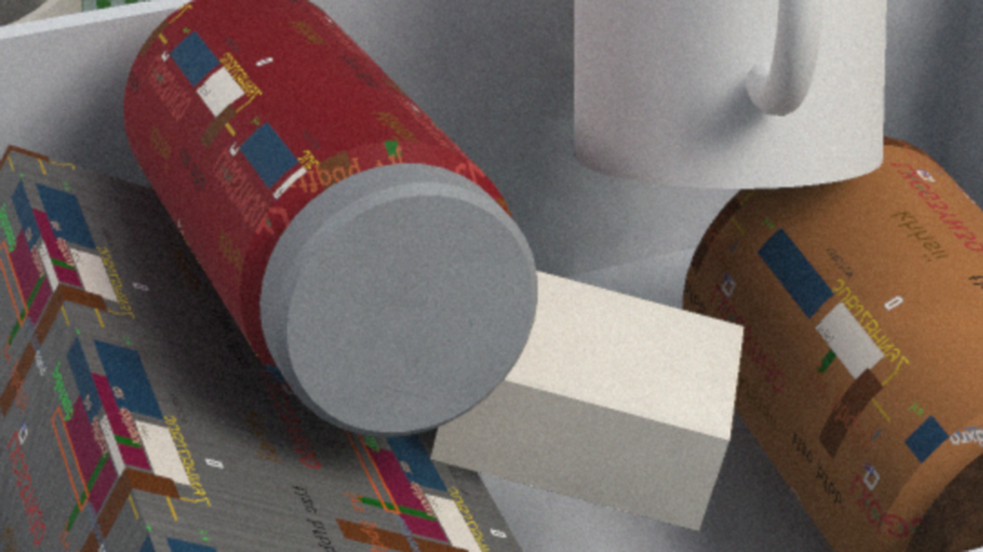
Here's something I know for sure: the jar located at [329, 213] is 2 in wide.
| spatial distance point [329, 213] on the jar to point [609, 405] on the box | 3 in |
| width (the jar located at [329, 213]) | 2 in |
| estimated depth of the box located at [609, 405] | 17 in |
